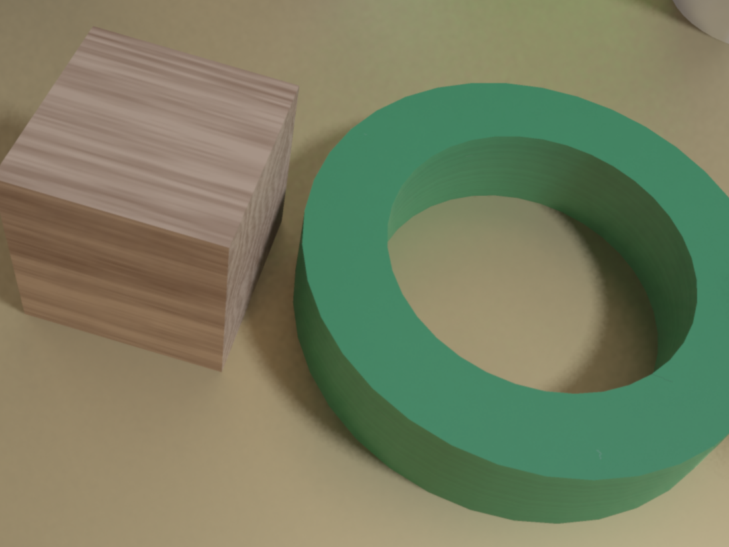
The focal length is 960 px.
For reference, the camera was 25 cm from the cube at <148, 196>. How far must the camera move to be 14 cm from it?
It works out to 11 cm.
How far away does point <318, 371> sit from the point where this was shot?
The camera is 29 cm from point <318, 371>.
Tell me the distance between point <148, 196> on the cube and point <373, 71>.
It comes to 16 cm.
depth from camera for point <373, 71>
It's 38 cm away.
